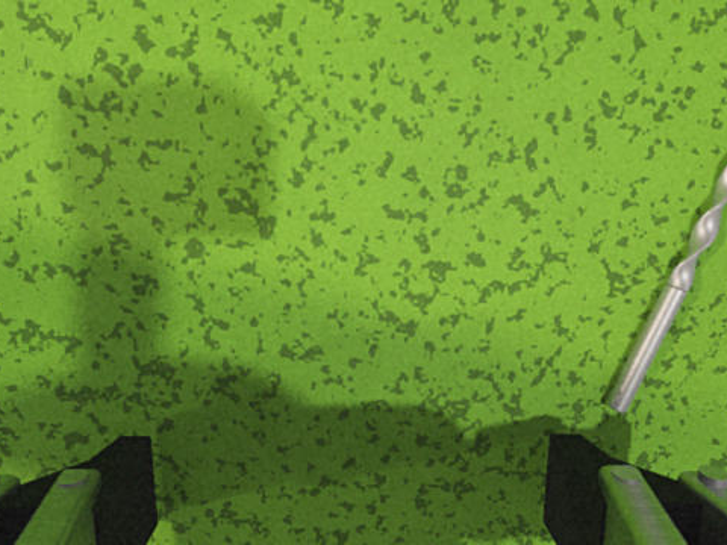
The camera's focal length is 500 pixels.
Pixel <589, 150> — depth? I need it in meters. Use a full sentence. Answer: In camera coordinates, pixel <589, 150> has a depth of 0.099 m.
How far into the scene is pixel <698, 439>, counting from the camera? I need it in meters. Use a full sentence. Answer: The camera sees pixel <698, 439> at a depth of 0.112 m.
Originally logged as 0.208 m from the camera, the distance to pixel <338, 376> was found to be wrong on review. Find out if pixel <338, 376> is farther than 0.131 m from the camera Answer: no
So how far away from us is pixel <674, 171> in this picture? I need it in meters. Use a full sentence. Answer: The distance from the camera to pixel <674, 171> is 0.101 m.
